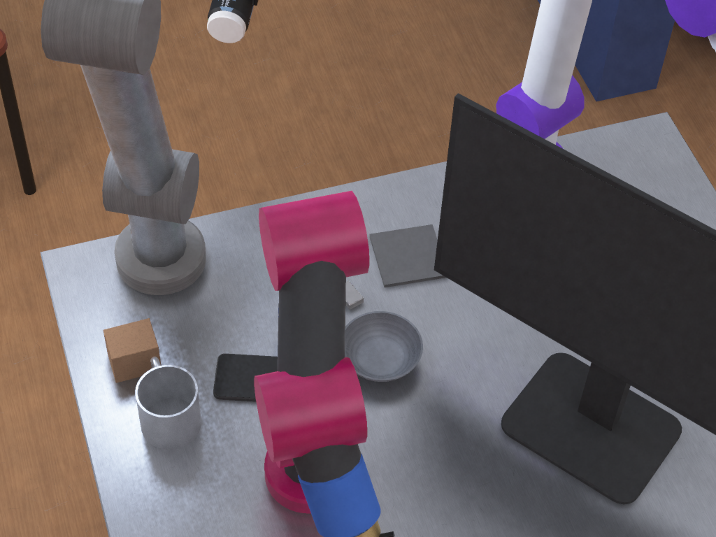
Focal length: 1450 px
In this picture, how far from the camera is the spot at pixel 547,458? The spot at pixel 547,458 sits about 2.03 m away.
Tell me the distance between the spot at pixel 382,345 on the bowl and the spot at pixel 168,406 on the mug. The distance is about 0.33 m.
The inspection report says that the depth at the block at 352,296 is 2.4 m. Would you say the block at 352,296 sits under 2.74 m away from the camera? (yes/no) yes
